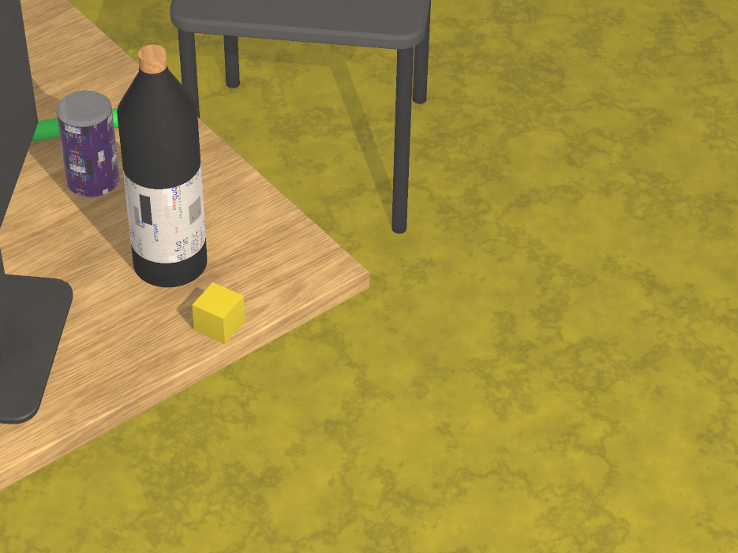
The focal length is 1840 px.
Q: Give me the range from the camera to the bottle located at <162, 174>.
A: 203 centimeters.
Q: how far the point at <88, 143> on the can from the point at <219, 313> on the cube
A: 29 centimeters.
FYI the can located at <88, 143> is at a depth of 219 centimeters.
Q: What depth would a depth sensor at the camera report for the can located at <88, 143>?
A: 219 centimeters.
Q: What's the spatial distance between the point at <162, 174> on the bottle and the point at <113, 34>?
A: 189 centimeters.
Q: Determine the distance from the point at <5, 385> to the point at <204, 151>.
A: 45 centimeters.
